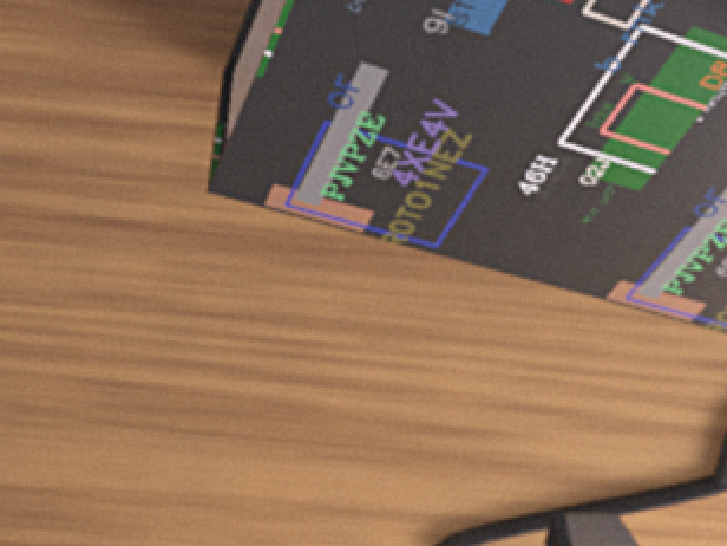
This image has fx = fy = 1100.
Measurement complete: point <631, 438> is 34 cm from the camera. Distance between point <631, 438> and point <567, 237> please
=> Straight line: 13.9 cm.
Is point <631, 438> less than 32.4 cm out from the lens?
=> No.
